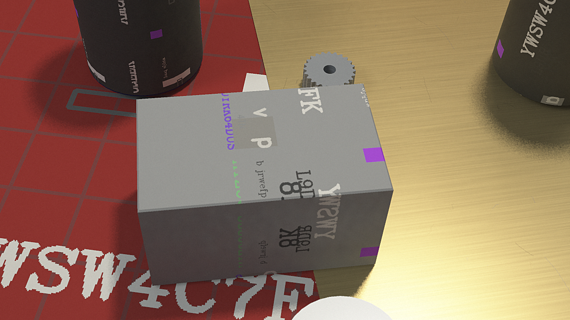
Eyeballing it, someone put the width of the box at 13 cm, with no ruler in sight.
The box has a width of 11.6 cm.
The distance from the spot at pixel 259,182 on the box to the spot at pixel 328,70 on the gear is 15.1 cm.
